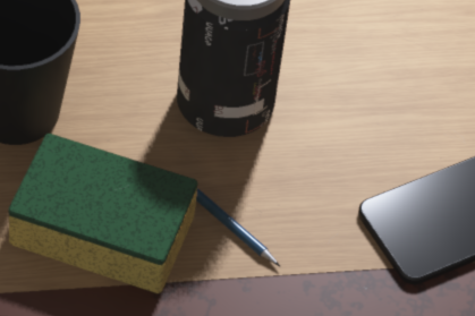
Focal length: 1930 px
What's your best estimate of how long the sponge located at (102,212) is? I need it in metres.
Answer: 0.11 m.
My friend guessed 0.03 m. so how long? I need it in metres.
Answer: 0.11 m.
